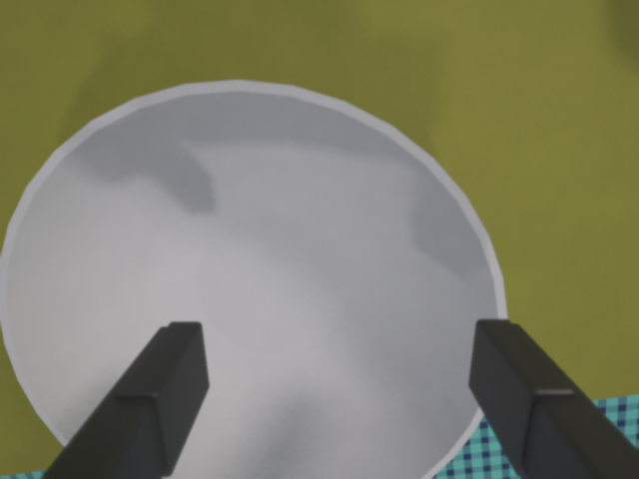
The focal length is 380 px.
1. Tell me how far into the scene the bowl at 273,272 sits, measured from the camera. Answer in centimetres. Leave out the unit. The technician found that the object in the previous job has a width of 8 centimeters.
18
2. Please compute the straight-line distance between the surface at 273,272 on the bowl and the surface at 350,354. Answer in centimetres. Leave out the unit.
6
